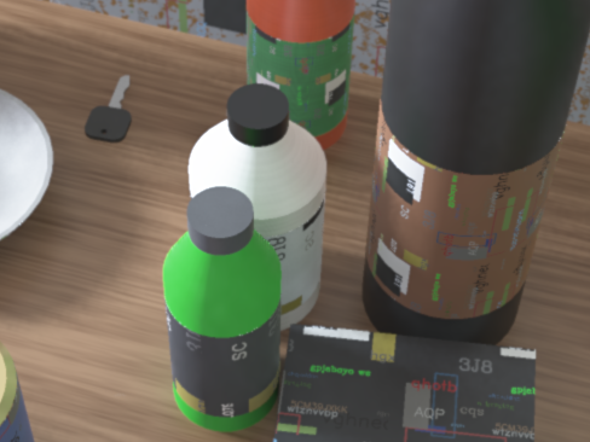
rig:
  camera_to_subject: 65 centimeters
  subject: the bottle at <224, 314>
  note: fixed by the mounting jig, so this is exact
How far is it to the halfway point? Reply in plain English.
Going by the figure you gave, it's 32.5 centimeters.
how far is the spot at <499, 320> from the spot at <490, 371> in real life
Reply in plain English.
I get 3.7 centimeters.
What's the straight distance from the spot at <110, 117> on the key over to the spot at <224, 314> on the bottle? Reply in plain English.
I get 25.2 centimeters.
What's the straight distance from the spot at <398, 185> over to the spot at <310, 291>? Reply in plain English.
It comes to 11.5 centimeters.
